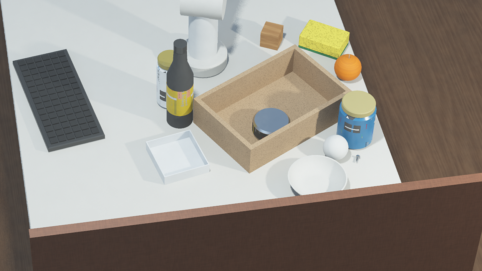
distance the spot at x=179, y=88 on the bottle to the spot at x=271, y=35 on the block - 0.36 m.
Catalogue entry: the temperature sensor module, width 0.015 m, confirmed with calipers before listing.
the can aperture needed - 0.09 m.
